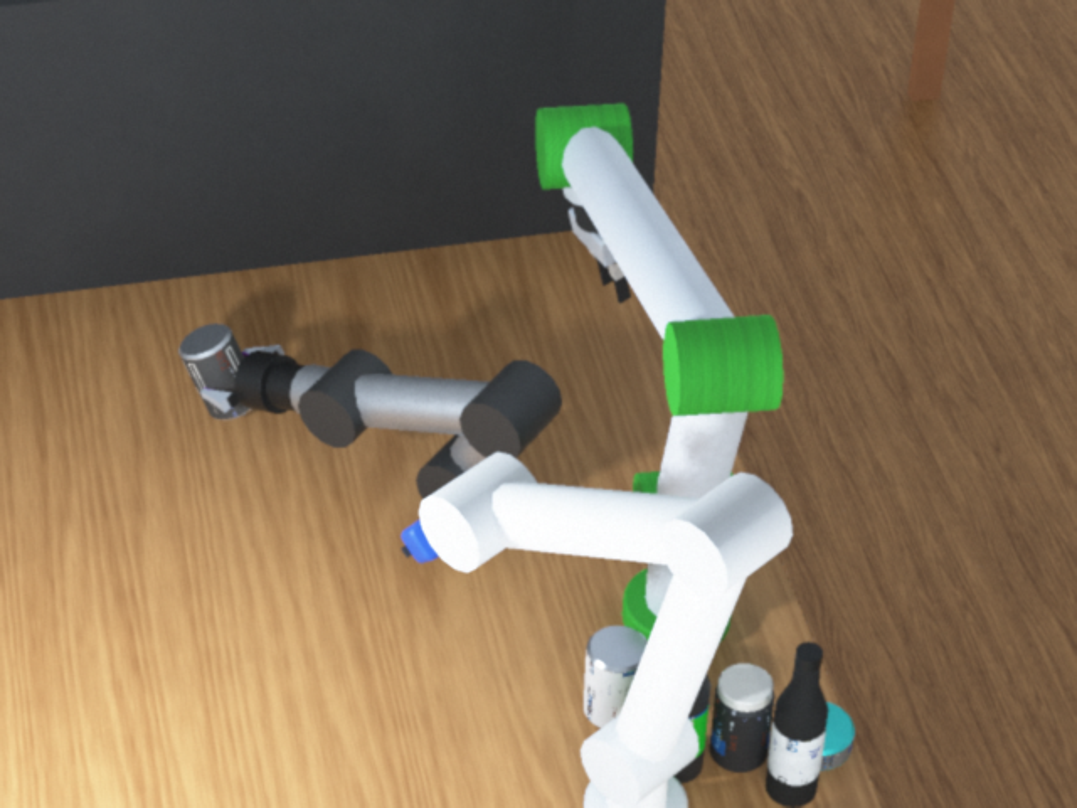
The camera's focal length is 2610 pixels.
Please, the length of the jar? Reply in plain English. around 0.13 metres
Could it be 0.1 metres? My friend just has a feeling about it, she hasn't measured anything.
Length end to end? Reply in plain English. It's 0.13 metres long.
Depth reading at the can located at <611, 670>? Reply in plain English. The depth is 3 metres.
